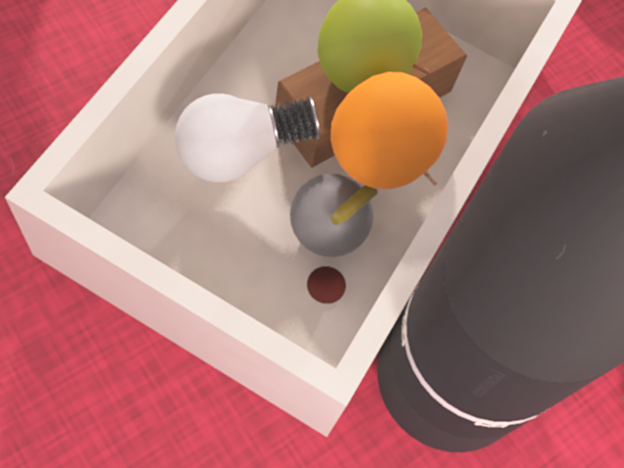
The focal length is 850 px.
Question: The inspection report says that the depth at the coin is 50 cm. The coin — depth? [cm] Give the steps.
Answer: Distance from the camera = 50.0 cm (your figure)
So the depth is 50.0 cm.
